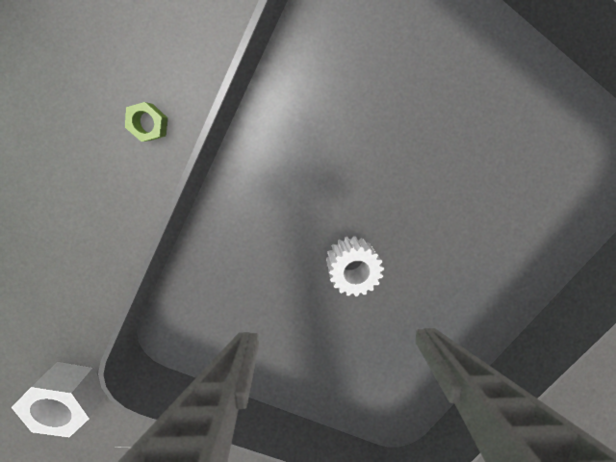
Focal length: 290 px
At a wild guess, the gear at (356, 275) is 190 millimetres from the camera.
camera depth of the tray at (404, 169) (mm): 158
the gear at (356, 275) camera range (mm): 169
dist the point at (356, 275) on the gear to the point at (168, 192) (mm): 116
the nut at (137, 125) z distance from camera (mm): 142
